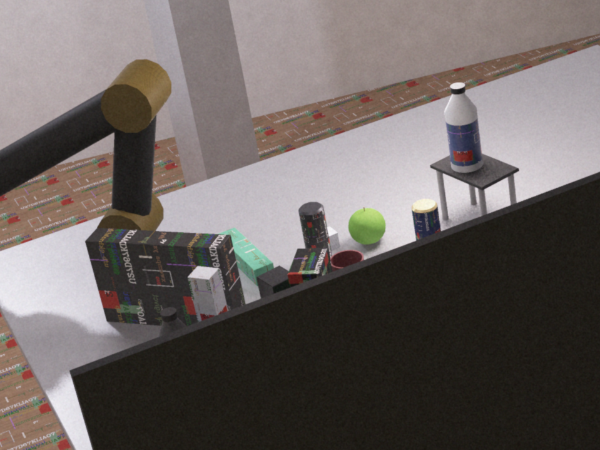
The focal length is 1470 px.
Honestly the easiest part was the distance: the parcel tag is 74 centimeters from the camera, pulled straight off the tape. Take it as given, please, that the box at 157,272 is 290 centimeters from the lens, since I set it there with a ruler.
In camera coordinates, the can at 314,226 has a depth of 302 centimeters.
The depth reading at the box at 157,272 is 290 centimeters.
